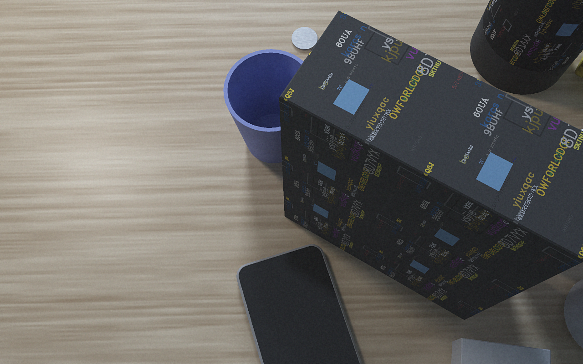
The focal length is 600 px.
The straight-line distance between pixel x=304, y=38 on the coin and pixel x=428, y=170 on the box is 30 centimeters.
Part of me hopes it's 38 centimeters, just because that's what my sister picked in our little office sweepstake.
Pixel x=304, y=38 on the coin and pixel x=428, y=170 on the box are 30 centimeters apart.
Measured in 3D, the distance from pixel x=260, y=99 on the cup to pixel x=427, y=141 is 24 centimeters.
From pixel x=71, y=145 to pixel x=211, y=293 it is 18 centimeters.
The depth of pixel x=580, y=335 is 45 centimeters.
